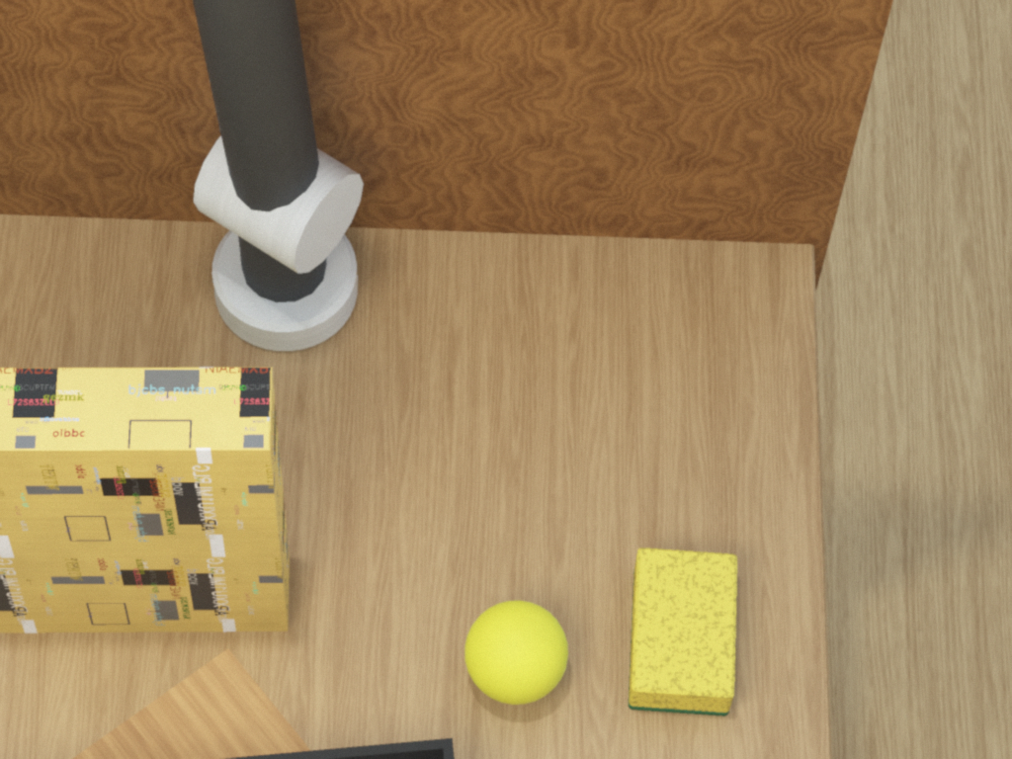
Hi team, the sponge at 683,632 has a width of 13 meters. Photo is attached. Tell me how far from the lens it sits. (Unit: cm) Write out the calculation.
13 meters can't be right, so I'll go by the picture.
True size ≈ 6.7 cm
Edges: (632, 629), (734, 634)
Apparent size = √((734 - 632)² + (634 - 629)²) = 102 px
Focal length ≈ 2720 px
Distance = focal length × true size / apparent size = 2720 × 6.7 / 102 = 178.7 cm
